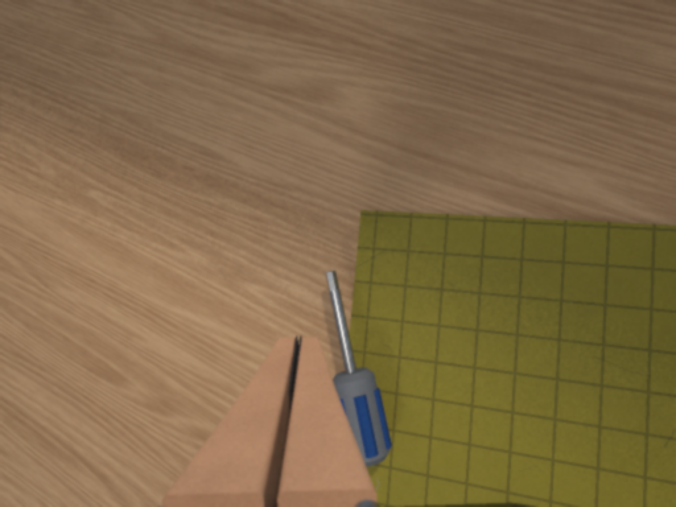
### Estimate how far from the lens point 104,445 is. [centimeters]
Around 24 centimetres.

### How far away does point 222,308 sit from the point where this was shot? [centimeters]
Around 23 centimetres.

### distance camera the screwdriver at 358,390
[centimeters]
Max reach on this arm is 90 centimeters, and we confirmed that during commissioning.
Around 18.2 centimetres.

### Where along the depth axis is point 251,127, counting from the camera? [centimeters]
Around 23.7 centimetres.

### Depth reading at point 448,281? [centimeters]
Around 19.9 centimetres.

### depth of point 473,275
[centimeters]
Around 19.6 centimetres.

